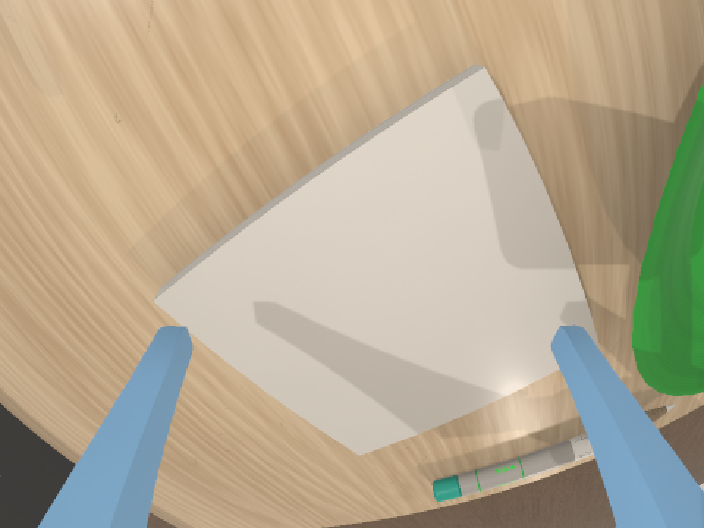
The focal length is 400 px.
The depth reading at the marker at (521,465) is 16.8 centimetres.
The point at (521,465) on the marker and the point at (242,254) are 16.8 centimetres apart.
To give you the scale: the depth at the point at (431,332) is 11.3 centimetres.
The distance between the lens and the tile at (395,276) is 10.1 centimetres.
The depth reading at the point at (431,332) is 11.3 centimetres.
